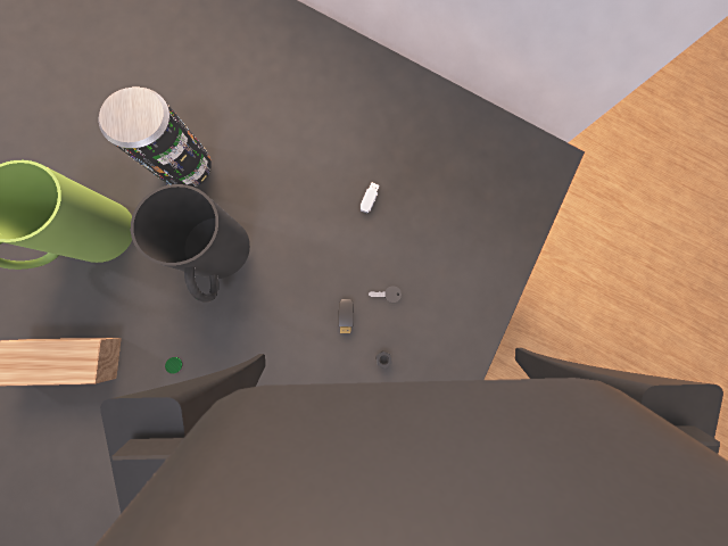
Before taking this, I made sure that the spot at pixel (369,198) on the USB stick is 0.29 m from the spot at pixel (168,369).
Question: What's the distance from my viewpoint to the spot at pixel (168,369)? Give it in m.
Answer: 0.311 m

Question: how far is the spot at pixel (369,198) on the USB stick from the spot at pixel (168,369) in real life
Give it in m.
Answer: 0.29 m

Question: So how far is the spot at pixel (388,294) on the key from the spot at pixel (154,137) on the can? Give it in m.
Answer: 0.271 m

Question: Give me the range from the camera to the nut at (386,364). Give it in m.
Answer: 0.318 m

